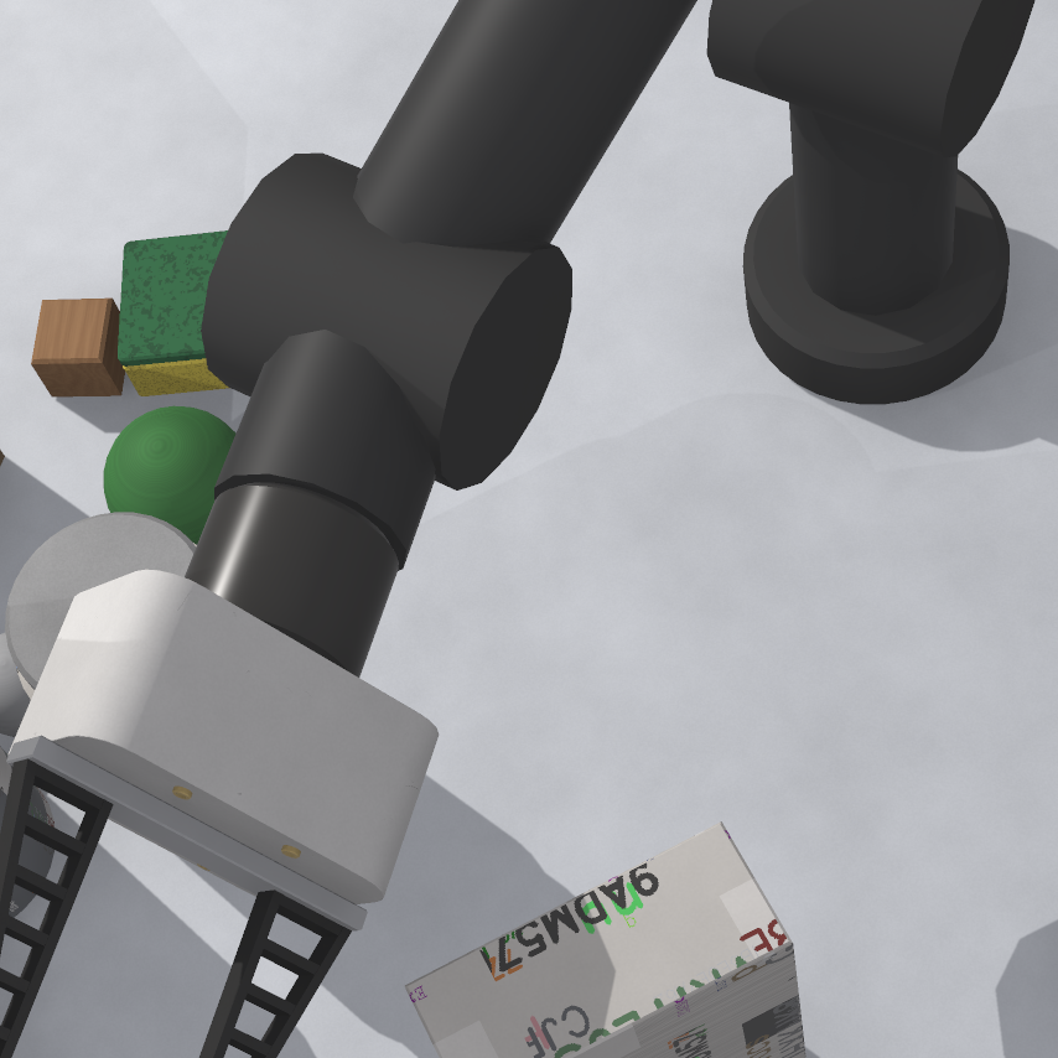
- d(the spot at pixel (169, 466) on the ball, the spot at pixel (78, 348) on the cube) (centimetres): 8.8
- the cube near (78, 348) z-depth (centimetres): 92
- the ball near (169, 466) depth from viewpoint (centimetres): 85.8
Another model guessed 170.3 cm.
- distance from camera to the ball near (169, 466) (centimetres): 85.8
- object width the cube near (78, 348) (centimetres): 3.3
